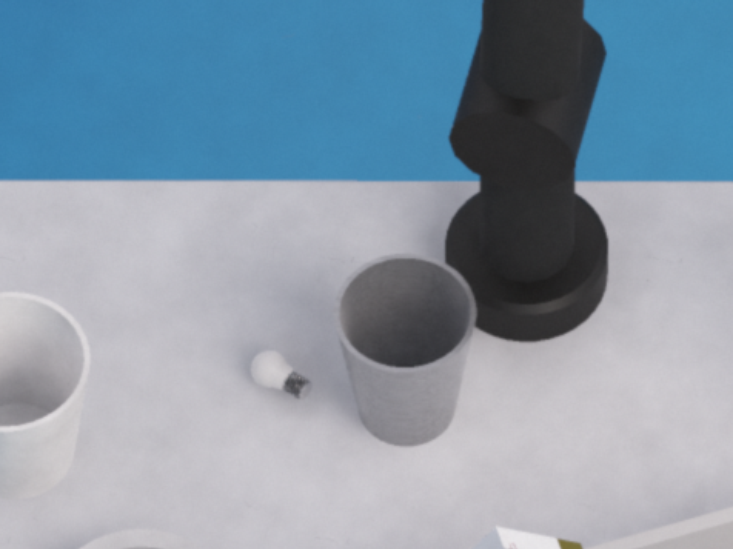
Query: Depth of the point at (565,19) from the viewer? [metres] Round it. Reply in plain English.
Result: About 3.3 m.
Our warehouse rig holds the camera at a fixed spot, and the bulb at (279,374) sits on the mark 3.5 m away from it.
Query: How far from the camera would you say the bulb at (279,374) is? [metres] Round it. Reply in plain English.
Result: No need to estimate: it's 3.5 m.
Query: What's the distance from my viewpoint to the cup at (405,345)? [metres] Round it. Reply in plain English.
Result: Depth: 3.5 m.
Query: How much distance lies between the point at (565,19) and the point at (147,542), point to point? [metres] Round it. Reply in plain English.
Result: I get 0.4 m.
